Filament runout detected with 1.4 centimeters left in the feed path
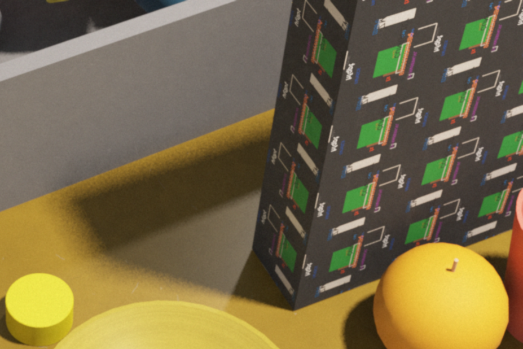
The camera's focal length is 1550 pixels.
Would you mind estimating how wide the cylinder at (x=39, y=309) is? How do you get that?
Depth ~ 95.4 cm
Edge pixels: (5, 309), (73, 309)
Size in pixels = 73 - 5 = 68 px
Actual size = depth * size in pixels / focal length = 95.4 * 68 / 1550 = 4.2 cm
